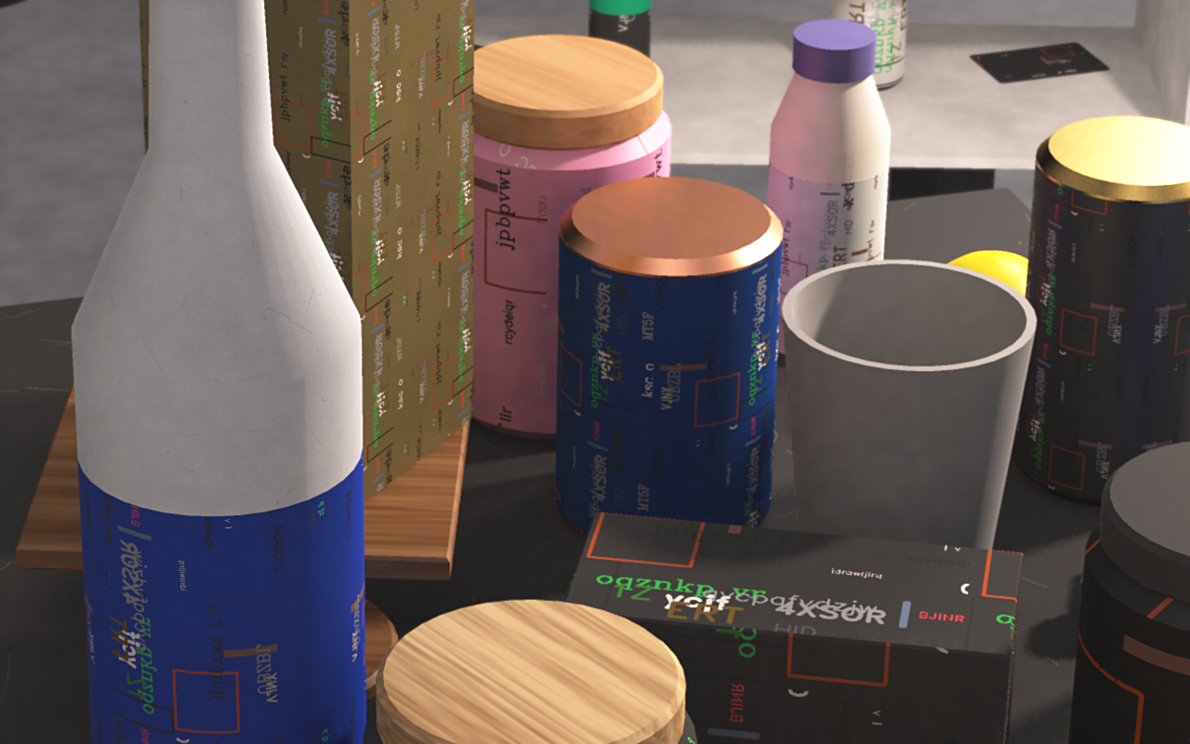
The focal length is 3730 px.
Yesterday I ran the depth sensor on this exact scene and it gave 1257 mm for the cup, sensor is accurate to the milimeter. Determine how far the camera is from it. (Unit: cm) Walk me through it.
Depth ≈ 125.7 cm, as given
No estimate is needed, so the answer is 125.7 cm.
